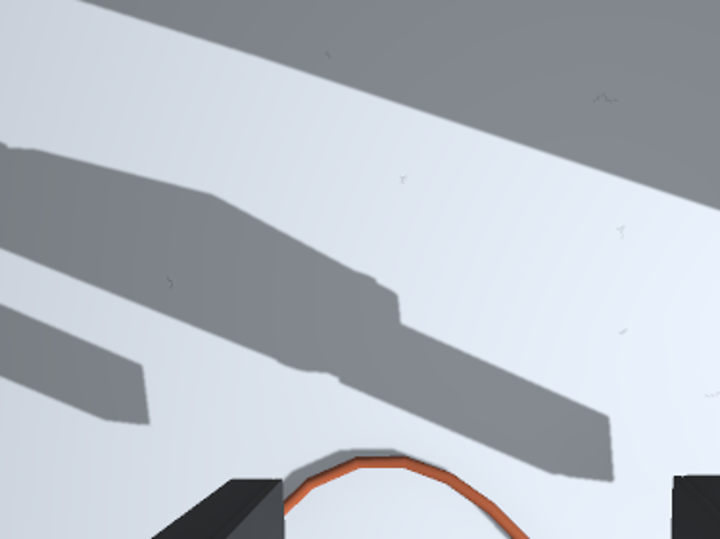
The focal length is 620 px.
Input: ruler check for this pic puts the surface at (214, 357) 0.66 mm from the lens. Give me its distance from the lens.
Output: That 0.66 mm doesn't fit this picture. I'd estimate 181 mm.
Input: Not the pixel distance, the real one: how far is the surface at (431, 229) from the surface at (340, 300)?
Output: Just about 31 mm.
